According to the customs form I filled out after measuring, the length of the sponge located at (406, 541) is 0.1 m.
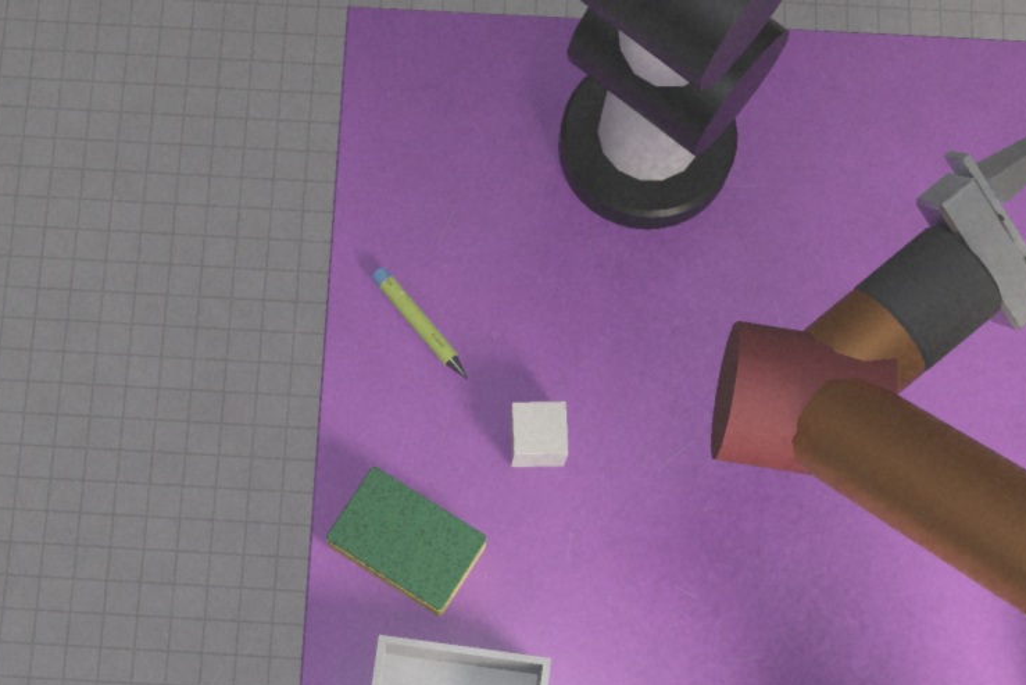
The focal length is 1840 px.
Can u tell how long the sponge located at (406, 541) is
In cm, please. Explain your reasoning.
Real size = 10.0 cm (as stated)
Answer: 10.0 cm
